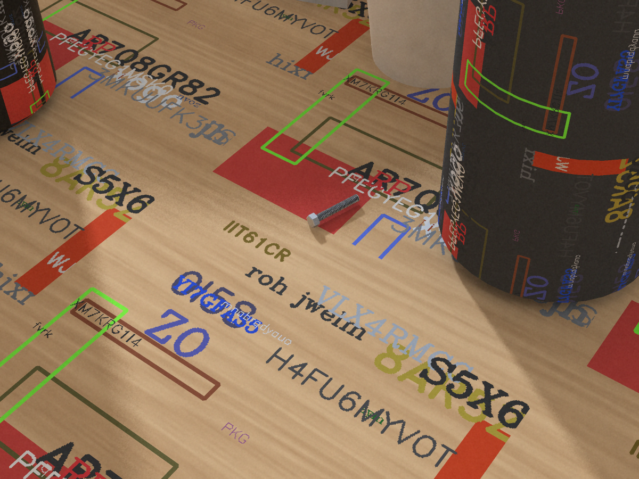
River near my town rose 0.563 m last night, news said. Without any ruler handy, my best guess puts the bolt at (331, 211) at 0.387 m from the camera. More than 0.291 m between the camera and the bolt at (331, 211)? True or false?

true

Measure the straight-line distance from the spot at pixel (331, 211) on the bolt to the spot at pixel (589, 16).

approx 0.138 m

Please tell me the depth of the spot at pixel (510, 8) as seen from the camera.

0.257 m or so.

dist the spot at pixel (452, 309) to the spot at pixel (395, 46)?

Estimated: 0.131 m.

